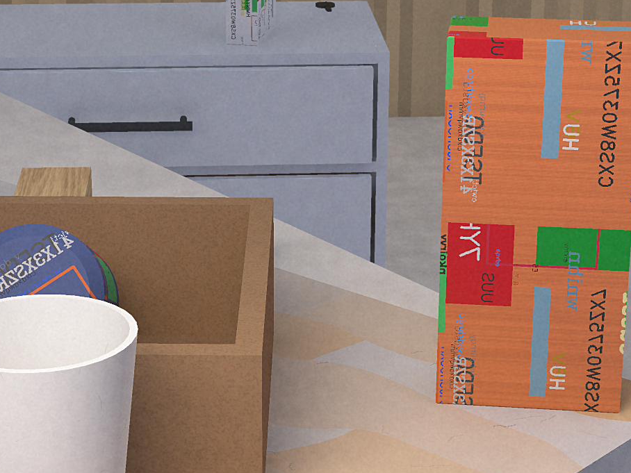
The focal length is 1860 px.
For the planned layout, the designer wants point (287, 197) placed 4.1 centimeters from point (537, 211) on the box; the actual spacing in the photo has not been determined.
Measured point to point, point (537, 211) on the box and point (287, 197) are 135.5 centimeters apart.
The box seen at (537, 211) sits 85.5 centimeters from the camera.
